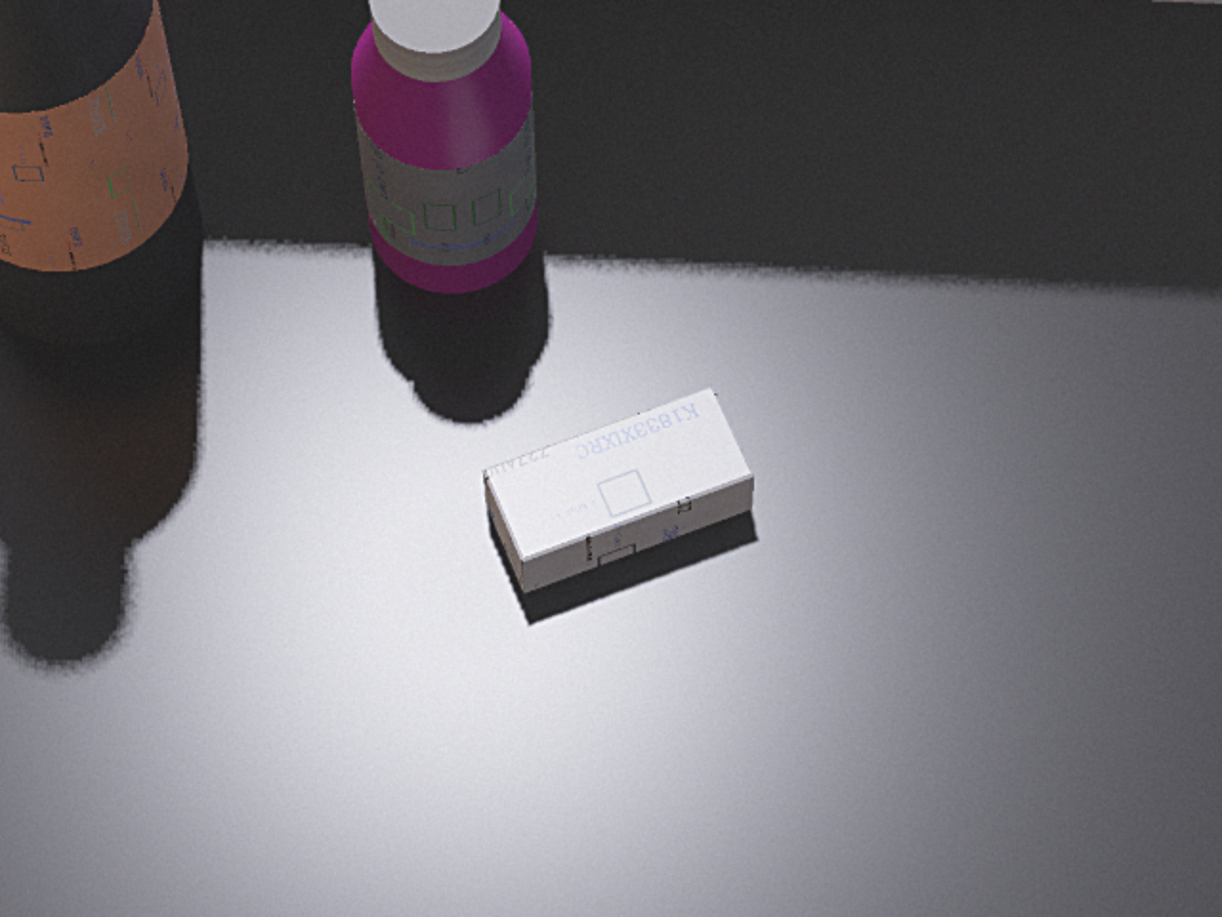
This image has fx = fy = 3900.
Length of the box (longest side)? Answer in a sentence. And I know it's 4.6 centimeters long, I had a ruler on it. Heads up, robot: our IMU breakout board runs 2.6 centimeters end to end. No need to estimate: it's 4.6 centimeters.
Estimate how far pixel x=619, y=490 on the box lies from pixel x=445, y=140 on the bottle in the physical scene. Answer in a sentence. I get 7 centimeters.
